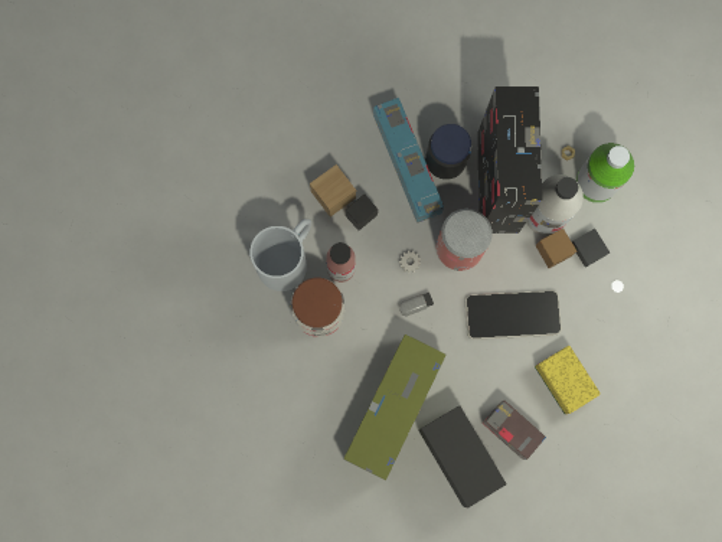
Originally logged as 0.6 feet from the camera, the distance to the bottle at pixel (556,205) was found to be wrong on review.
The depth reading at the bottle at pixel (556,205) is 5 feet.
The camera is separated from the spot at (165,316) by 5.3 feet.
